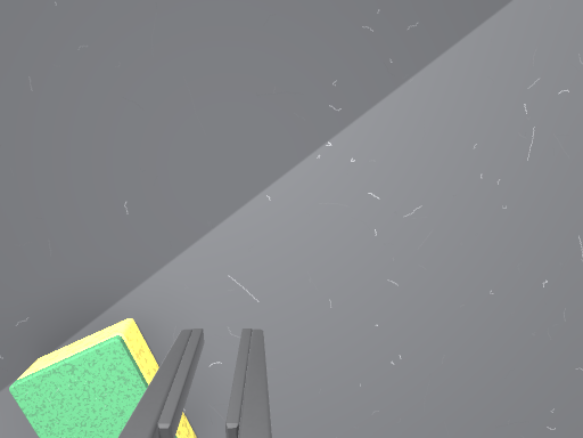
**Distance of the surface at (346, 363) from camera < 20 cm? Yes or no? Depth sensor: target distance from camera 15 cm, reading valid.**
Yes.

